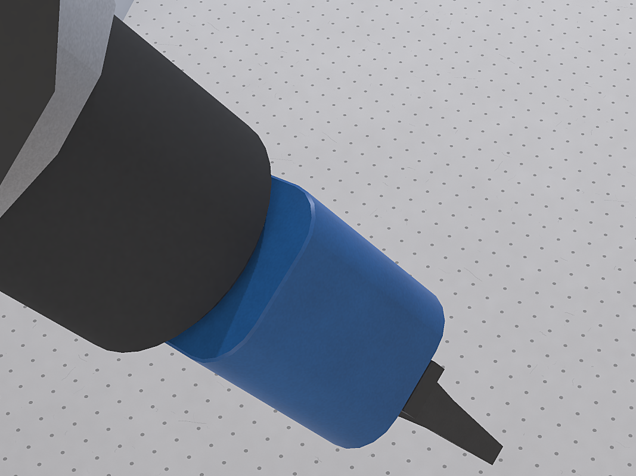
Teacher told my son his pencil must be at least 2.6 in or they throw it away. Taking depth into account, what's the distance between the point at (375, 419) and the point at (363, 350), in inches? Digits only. 0.8
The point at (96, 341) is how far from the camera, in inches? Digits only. 11.9
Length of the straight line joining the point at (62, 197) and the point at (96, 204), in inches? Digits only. 0.3
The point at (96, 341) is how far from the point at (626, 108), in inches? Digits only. 25.6
